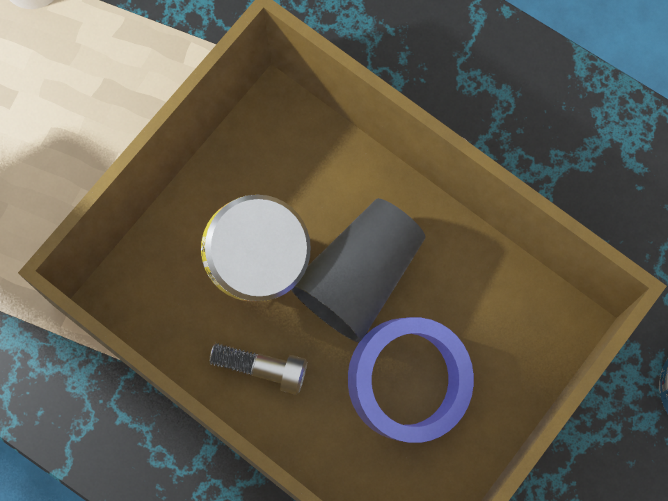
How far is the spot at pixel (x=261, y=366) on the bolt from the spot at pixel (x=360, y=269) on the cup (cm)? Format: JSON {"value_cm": 11.8}
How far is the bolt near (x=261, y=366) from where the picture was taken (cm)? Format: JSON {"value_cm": 103.7}
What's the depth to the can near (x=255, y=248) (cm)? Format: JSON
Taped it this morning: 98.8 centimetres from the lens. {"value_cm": 98.8}
